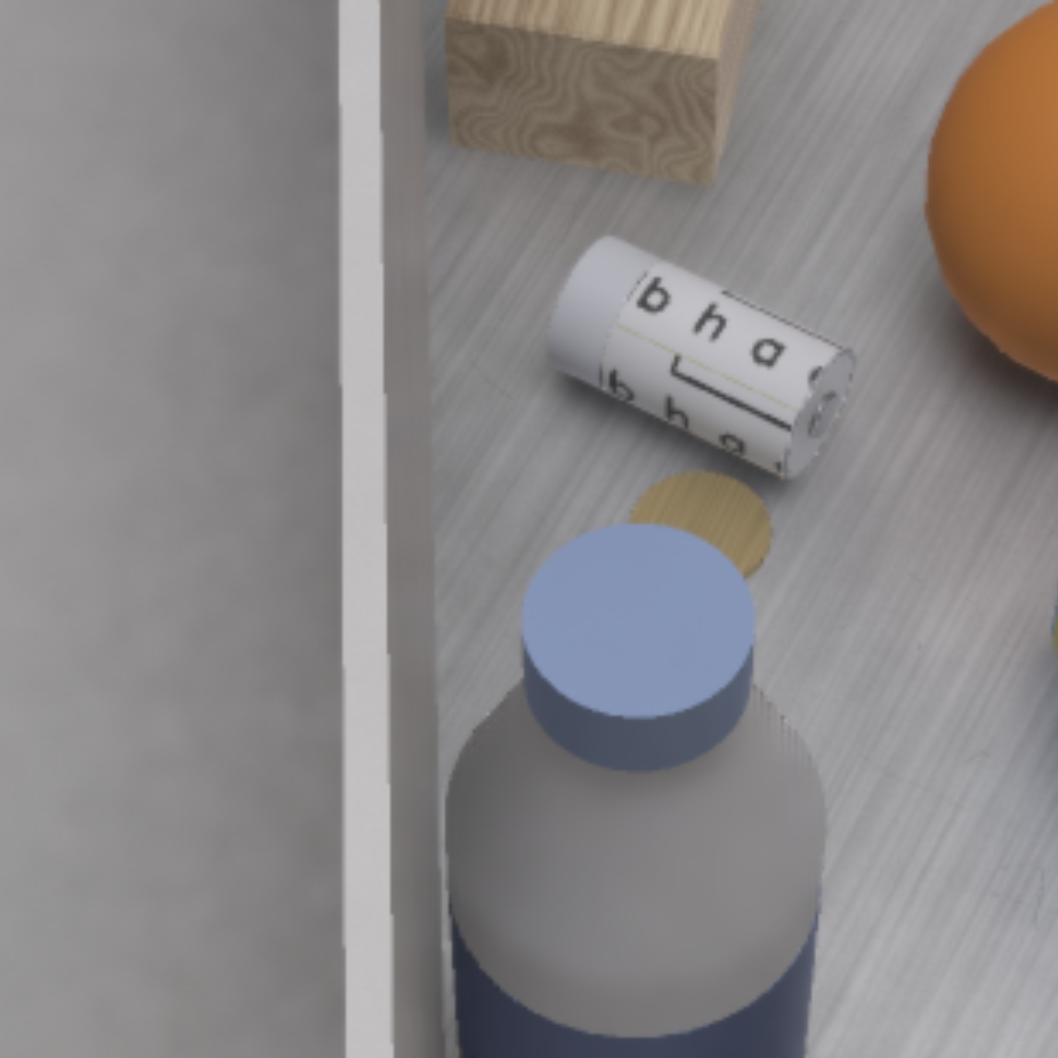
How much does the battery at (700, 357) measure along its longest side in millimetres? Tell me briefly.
Roughly 54 mm at its longest.
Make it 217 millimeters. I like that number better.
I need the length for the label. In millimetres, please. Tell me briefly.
My estimate is 54 mm.
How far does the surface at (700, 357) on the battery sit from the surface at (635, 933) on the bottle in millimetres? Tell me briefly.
About 195 mm, straight-line.
